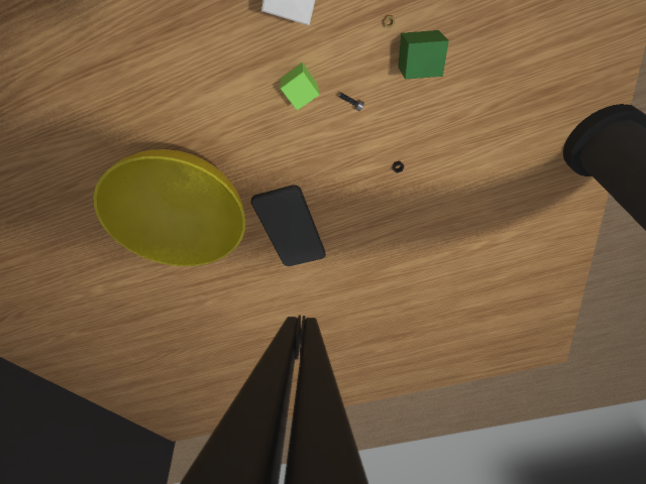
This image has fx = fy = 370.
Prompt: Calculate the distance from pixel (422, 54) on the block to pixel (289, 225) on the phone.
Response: About 27.1 cm.

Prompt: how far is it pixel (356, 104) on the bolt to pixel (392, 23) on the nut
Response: About 8.3 cm.

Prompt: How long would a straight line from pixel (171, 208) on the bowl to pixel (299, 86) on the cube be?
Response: About 24.4 cm.

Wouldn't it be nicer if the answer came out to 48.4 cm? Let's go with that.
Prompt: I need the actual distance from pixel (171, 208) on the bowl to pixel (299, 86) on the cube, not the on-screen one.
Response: About 24.4 cm.

